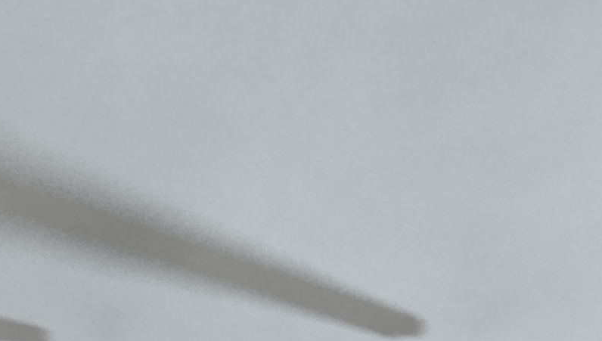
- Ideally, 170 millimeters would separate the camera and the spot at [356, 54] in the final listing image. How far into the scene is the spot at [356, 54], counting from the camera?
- 84 millimeters
